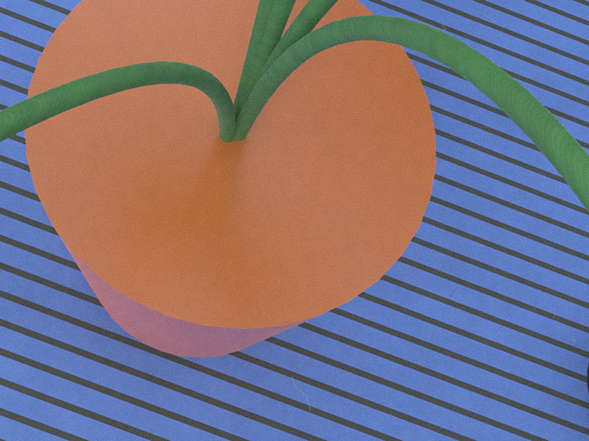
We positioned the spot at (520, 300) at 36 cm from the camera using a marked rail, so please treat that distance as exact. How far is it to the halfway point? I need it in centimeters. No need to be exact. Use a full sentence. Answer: That comes to 18 cm.
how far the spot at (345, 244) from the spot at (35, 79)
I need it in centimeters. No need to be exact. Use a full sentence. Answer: Measured point to point, the spot at (345, 244) and the spot at (35, 79) are 8 cm apart.
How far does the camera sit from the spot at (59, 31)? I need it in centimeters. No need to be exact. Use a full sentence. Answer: The spot at (59, 31) is at a depth of 26 cm.
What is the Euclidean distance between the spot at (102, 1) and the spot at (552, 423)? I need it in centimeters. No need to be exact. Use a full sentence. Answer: A straight line from the spot at (102, 1) to the spot at (552, 423) would be 19 cm long.
